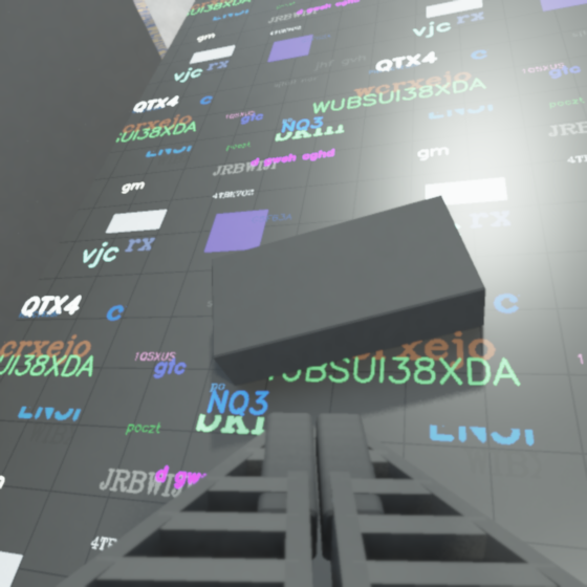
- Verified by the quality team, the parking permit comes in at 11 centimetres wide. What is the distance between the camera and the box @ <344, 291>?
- 22.8 centimetres
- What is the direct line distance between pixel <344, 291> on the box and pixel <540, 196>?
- 12.8 centimetres
